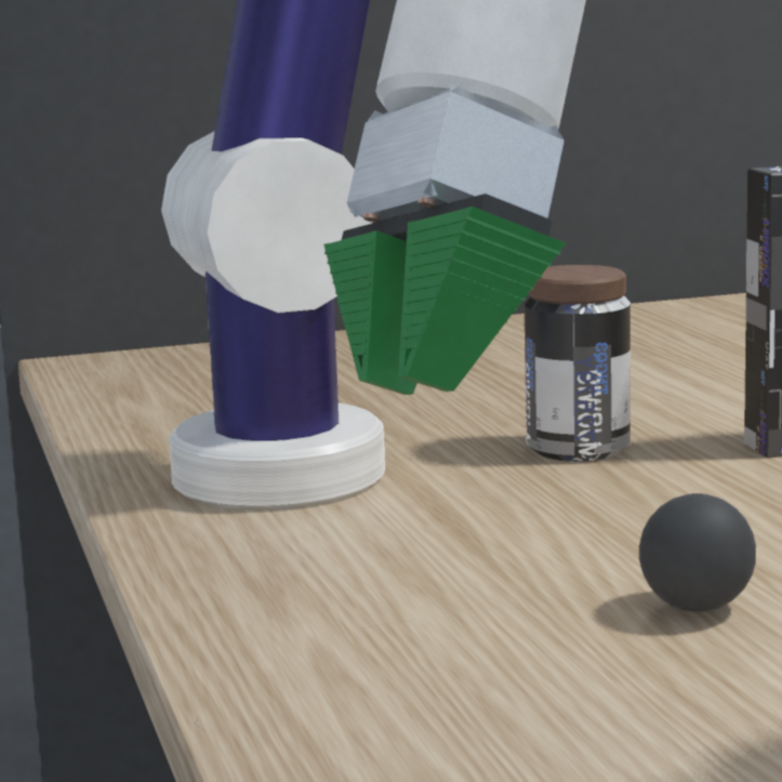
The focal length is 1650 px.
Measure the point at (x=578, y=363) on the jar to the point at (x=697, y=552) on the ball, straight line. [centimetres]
From the point at (x=578, y=363) on the jar to the point at (x=697, y=552) on the ball it is 28.1 centimetres.
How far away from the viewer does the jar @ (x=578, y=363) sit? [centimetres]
The z-distance from the camera to the jar @ (x=578, y=363) is 102.9 centimetres.
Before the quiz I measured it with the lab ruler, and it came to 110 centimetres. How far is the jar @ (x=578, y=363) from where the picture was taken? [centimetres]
The depth of the jar @ (x=578, y=363) is 110 centimetres.
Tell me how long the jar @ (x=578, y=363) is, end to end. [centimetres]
The longest visible dimension of the jar @ (x=578, y=363) is 13.3 centimetres.
